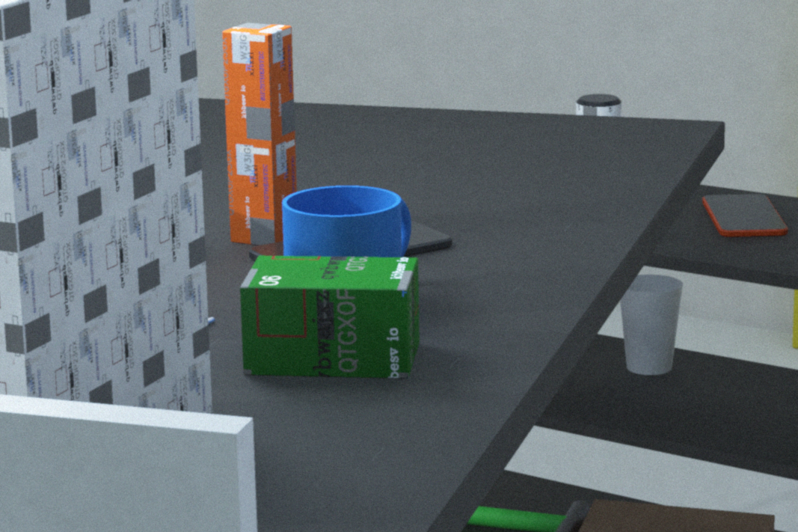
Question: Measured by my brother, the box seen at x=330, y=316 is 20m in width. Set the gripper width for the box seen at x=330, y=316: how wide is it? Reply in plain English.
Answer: Roughly 0.12m. The 20m figure must have the wrong number or unit.

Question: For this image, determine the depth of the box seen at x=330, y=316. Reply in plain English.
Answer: That's 1.58m.

